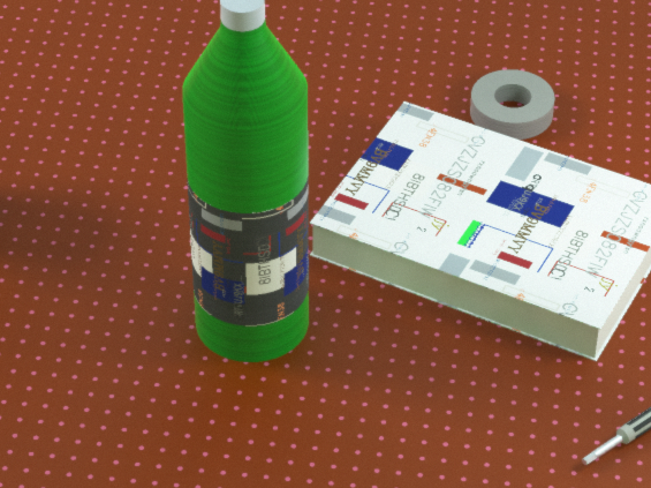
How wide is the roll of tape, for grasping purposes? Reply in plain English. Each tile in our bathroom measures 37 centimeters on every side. roughly 7 centimeters
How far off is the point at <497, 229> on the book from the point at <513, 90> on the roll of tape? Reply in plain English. That's roughly 20 centimeters.
